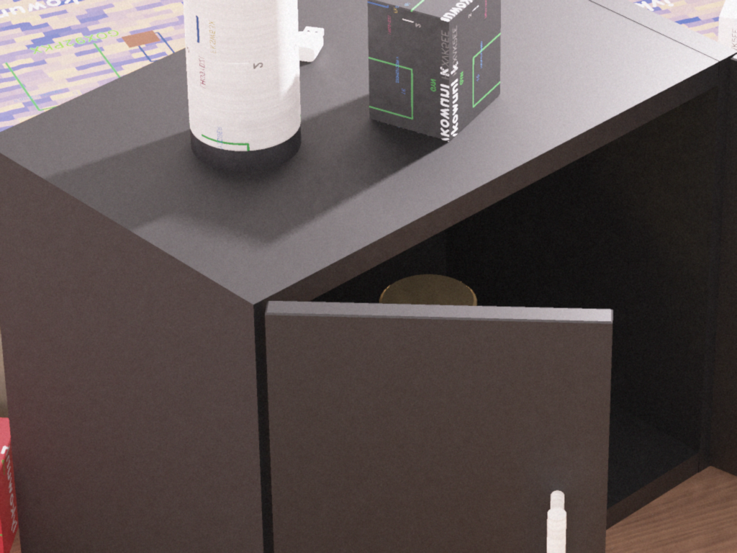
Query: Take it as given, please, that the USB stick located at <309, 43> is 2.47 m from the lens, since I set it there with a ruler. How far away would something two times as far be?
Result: That comes to 4.94 m.
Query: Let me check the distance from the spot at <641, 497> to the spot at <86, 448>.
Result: Straight line: 0.47 m.
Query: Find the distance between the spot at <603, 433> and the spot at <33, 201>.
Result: I get 0.45 m.
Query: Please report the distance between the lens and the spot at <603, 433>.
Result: 2.22 m from the camera.
